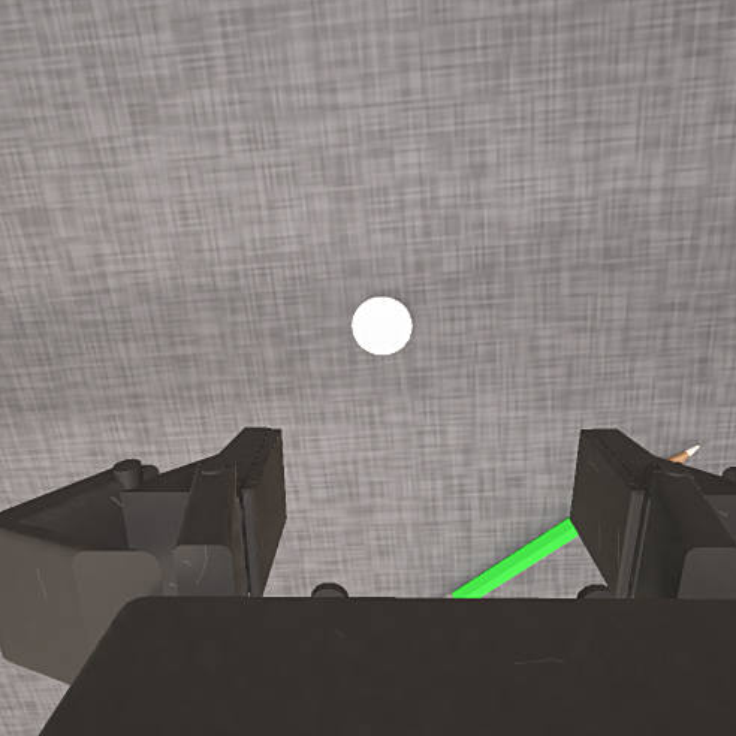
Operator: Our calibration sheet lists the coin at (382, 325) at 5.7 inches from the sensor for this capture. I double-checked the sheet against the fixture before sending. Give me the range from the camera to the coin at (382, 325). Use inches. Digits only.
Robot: 5.7
